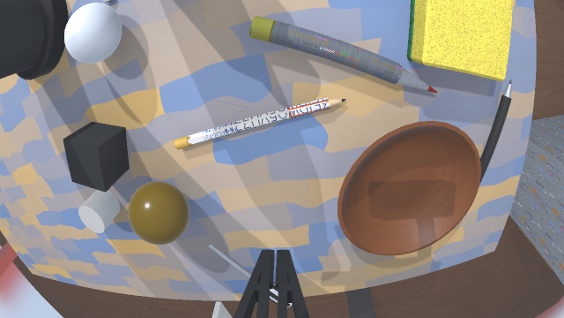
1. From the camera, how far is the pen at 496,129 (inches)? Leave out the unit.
6
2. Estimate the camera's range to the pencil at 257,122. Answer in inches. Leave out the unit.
7
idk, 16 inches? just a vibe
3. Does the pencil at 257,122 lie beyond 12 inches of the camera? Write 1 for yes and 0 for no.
0
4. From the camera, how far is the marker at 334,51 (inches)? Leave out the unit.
6
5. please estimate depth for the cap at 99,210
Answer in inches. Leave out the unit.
7
